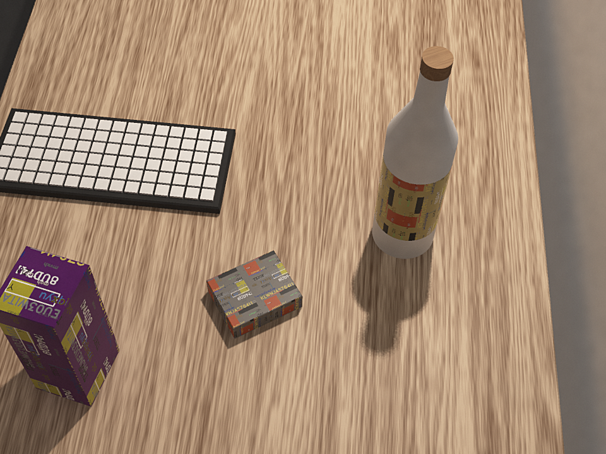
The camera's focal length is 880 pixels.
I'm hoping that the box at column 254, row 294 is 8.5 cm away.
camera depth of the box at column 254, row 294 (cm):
100.1
